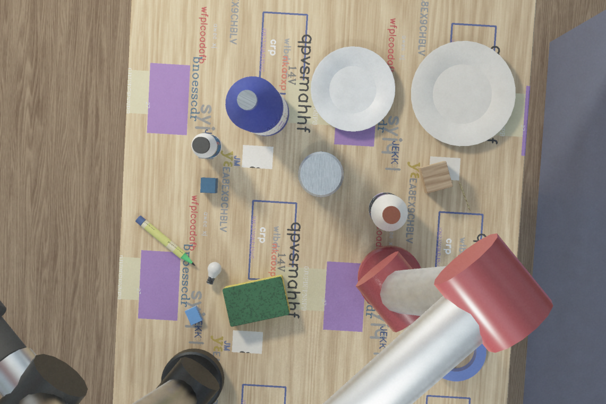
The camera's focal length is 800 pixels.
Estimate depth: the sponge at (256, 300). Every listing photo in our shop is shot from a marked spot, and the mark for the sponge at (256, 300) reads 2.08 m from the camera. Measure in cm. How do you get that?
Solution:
Depth ≈ 208.0 cm (as stated)
There's nothing to calculate: the depth is 208.0 cm.
